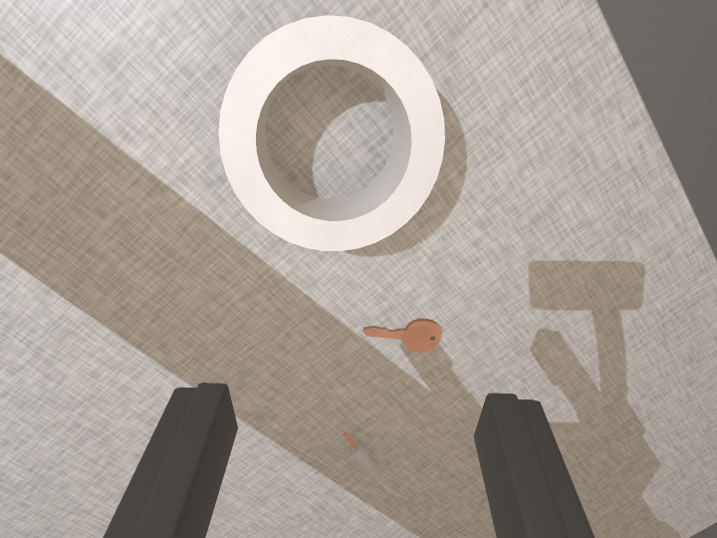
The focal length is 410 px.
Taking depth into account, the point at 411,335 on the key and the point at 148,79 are 0.23 m apart.
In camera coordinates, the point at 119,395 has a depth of 0.3 m.
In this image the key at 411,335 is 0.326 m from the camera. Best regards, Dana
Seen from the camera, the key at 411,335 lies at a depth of 0.326 m.
